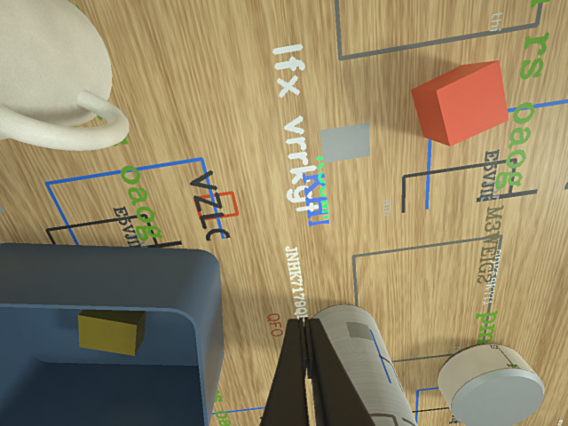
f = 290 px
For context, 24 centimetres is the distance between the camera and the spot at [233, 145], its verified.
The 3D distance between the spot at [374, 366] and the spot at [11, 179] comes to 35 centimetres.
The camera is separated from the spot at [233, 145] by 24 centimetres.
